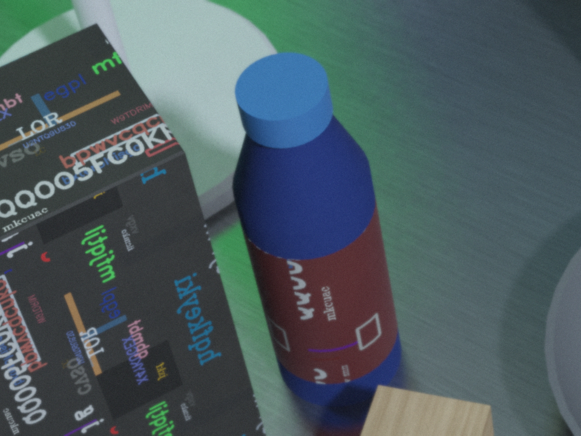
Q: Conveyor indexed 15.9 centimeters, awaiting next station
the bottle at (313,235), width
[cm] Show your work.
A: Distance: about 63.1 cm
Edge pixels: (245, 242), (378, 216)
Size in pixels = sqrt((378 - 245)^2 + (242 - 216)^2) = 136 px
Focal length: about 1850 px
Real size = distance * size in pixels / focal length = 63.1 * 136 / 1850 = 4.6 cm
